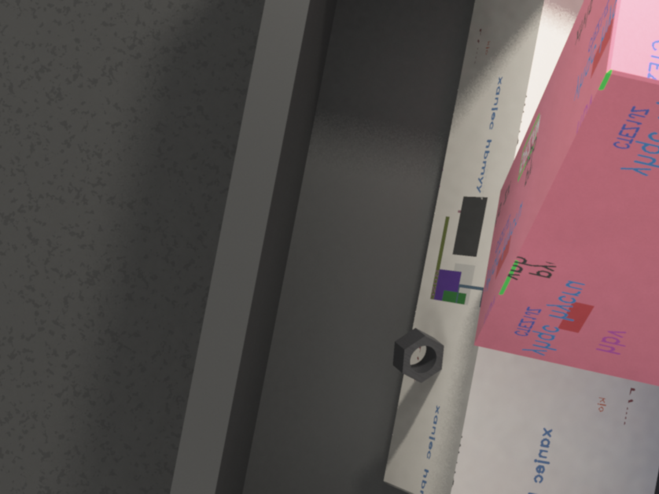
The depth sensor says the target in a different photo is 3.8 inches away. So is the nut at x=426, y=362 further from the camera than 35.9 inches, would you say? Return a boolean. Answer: False
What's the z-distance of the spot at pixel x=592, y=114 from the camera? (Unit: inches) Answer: Roughly 21.8 inches
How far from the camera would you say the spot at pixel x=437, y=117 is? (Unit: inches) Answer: Roughly 33.6 inches
